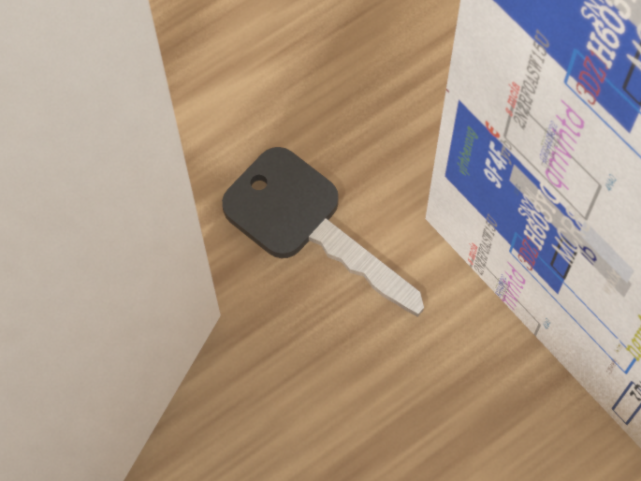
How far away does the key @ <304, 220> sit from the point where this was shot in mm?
roughly 318 mm
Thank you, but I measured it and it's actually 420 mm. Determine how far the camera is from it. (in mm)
420 mm
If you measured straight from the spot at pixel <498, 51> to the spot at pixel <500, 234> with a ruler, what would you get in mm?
roughly 82 mm
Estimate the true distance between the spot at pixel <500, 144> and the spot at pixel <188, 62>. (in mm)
roughly 141 mm
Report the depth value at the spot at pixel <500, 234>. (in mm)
roughly 380 mm
